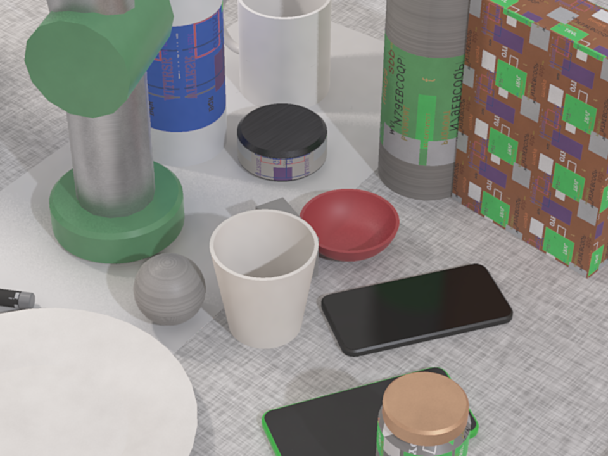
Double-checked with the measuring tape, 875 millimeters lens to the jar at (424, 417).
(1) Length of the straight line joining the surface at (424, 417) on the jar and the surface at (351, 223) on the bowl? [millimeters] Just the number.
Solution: 309
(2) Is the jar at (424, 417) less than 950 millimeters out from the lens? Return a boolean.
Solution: true
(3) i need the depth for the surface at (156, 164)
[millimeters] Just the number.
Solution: 1171
